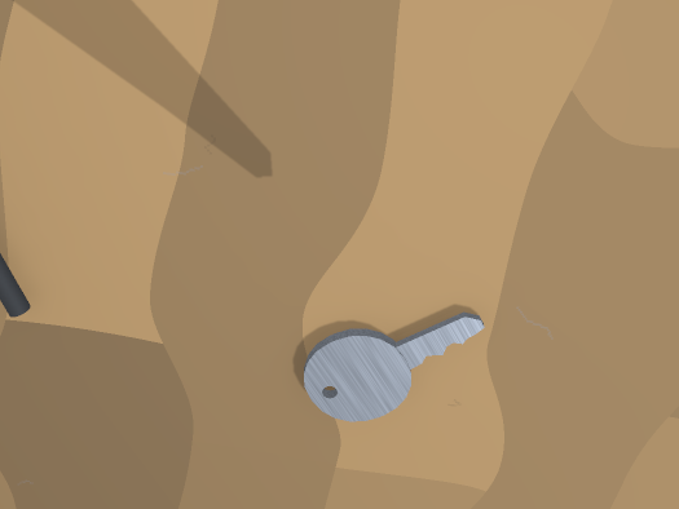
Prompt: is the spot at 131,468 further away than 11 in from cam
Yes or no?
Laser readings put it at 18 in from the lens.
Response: Yes

